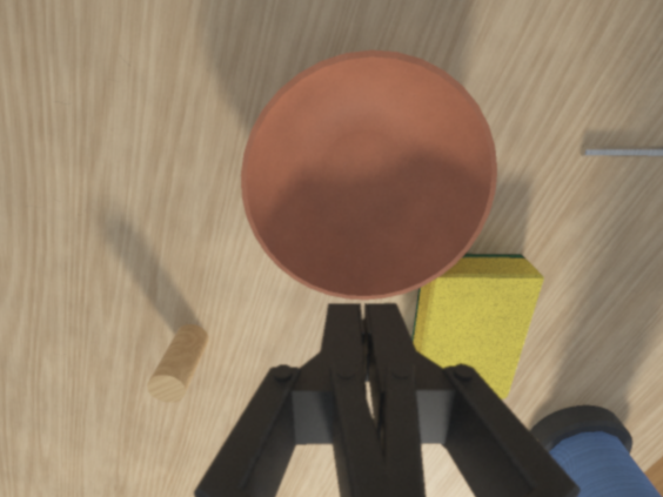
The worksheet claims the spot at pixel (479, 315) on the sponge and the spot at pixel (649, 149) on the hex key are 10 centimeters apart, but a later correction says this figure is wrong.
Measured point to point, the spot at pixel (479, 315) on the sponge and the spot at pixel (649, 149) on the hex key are 15 centimeters apart.
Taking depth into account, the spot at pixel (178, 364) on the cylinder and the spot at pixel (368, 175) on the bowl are 19 centimeters apart.
